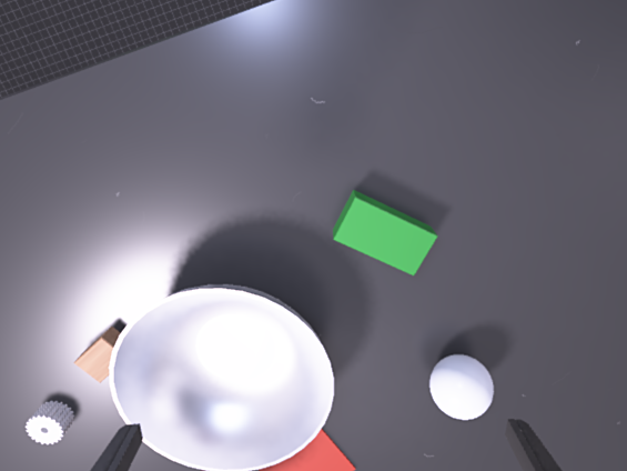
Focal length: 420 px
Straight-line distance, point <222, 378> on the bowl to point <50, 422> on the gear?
17.3 centimeters.
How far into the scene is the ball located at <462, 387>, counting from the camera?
36.8 centimeters.
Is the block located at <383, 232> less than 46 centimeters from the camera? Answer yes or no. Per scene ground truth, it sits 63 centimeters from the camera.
No.
